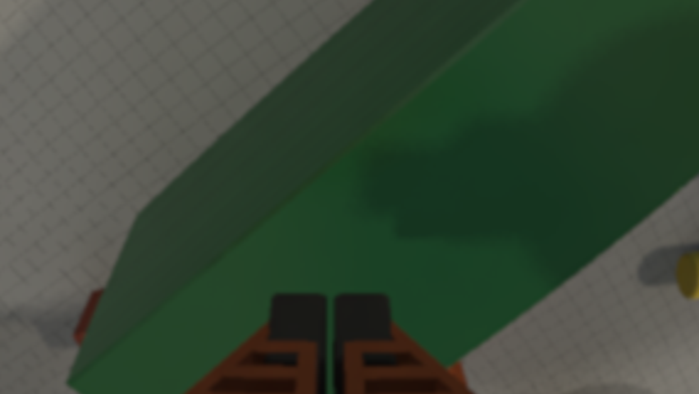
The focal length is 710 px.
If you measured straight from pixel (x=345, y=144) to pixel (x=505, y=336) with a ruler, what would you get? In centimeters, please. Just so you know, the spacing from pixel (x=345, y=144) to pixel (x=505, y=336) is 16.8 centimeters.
16.8
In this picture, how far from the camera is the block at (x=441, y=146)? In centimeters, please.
13.9
